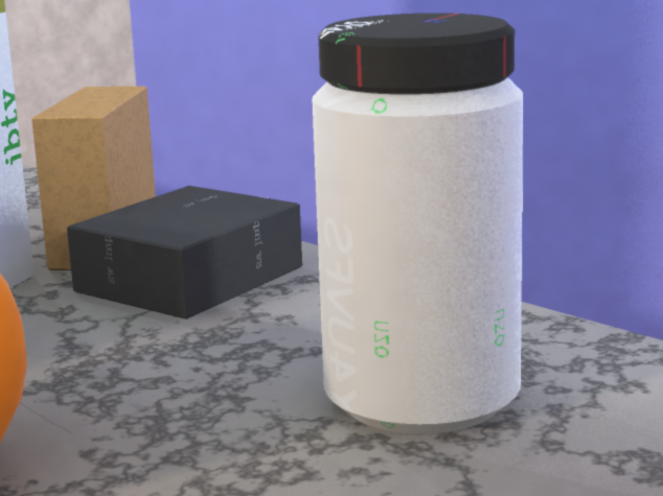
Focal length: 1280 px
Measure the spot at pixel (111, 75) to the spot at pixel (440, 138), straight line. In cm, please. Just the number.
336.6
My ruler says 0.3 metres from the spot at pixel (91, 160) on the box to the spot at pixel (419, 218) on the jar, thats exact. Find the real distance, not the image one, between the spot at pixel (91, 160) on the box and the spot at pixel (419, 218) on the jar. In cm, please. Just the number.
30
